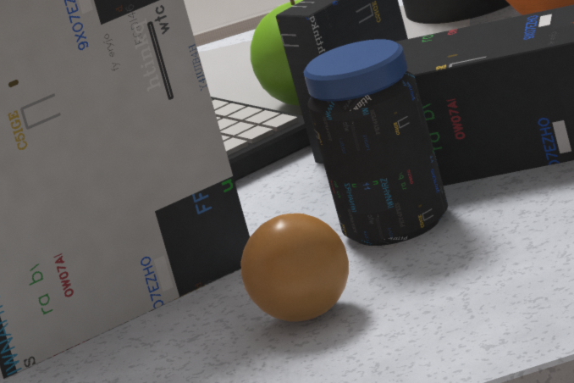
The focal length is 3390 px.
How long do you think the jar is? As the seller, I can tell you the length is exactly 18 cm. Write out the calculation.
Actual span ≈ 18.0 cm, as given
There's nothing to calculate: the length is 18.0 cm.
